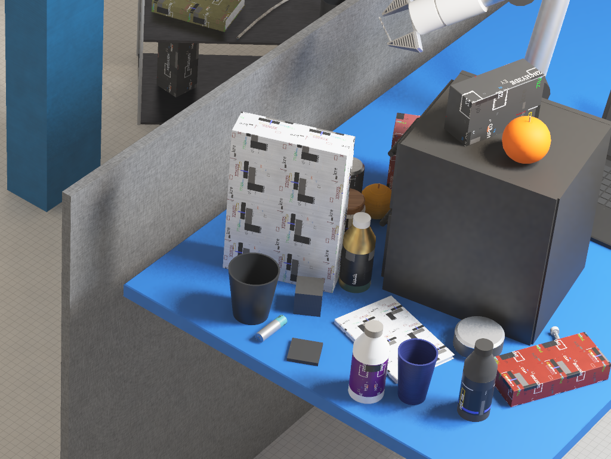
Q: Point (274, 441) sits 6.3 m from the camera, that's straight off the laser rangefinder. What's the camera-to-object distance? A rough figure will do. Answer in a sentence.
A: In camera coordinates, point (274, 441) has a depth of 6.3 m.
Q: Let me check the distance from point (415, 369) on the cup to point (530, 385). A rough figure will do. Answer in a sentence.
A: In the real scene, point (415, 369) on the cup and point (530, 385) are separated by 0.3 m, point to point.
